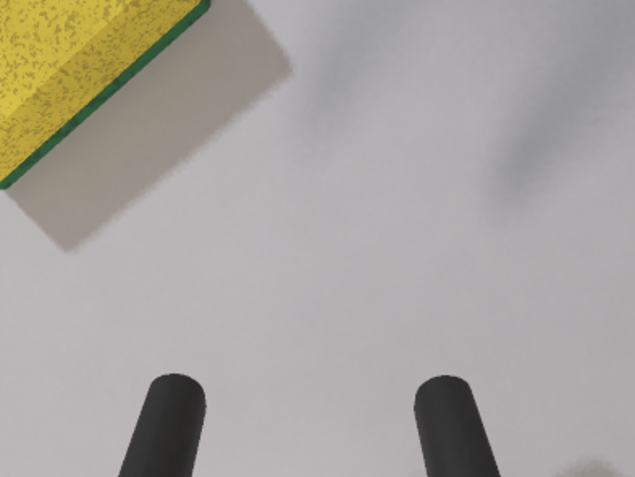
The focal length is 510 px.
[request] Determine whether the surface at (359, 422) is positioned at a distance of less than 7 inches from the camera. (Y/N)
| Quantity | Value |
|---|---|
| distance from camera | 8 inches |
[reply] N
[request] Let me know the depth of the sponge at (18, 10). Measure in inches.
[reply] 7 inches
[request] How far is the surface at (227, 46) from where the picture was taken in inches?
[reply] 8 inches
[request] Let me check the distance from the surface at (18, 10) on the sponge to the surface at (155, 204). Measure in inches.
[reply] 3 inches
